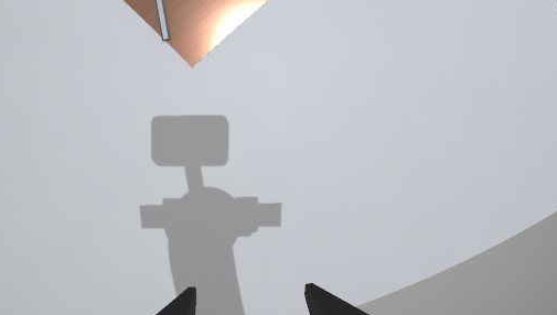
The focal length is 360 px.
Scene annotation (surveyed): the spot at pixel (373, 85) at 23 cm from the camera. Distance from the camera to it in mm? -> 230 millimeters
